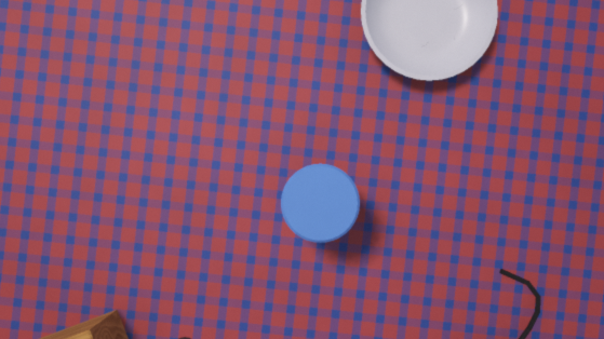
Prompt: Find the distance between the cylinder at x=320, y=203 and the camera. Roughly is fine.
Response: 12 inches

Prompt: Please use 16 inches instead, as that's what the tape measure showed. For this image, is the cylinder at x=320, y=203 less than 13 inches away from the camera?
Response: No

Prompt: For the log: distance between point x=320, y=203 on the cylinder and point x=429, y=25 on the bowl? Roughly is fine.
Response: 8 inches

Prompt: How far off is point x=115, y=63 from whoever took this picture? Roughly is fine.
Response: 20 inches

